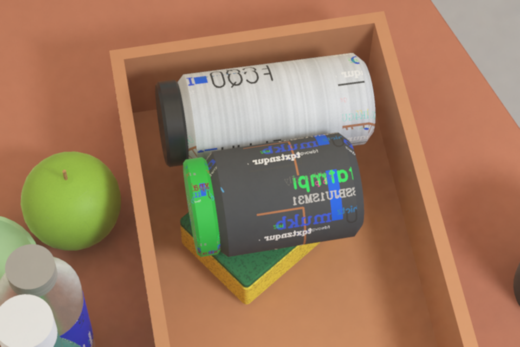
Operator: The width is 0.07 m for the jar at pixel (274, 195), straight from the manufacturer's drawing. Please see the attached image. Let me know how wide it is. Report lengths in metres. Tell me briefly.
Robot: The true width of the jar at pixel (274, 195) is 0.07 m.
